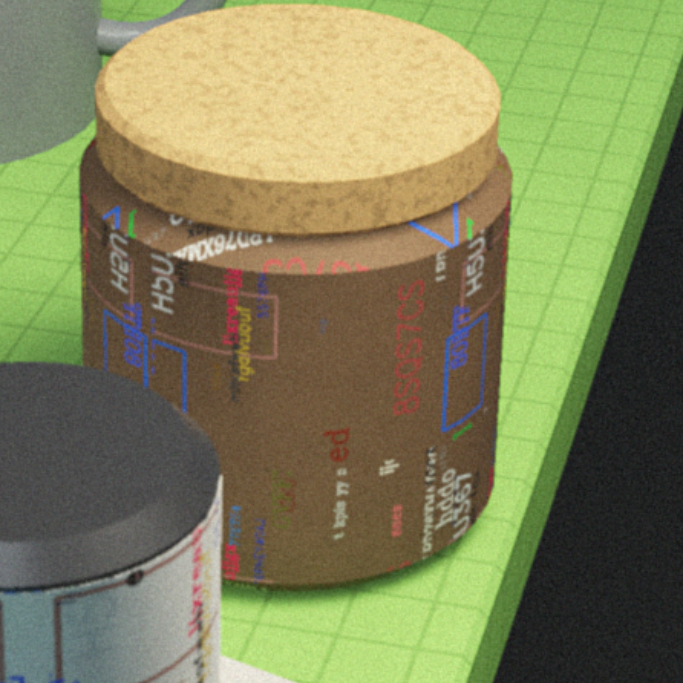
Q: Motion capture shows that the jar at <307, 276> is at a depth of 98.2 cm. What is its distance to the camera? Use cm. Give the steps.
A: Depth ≈ 98.2 cm, as given
So the depth is 98.2 cm.
